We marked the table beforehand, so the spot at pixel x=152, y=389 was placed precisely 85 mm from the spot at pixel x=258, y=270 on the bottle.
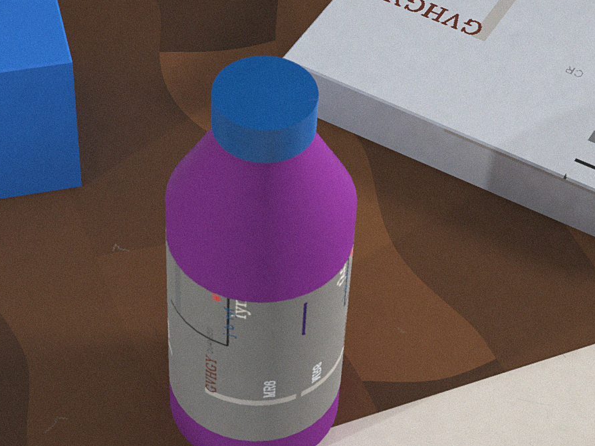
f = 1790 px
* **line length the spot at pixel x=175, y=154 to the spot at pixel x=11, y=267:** 62 mm
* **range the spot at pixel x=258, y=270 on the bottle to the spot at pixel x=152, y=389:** 85 mm
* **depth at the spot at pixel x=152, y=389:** 470 mm
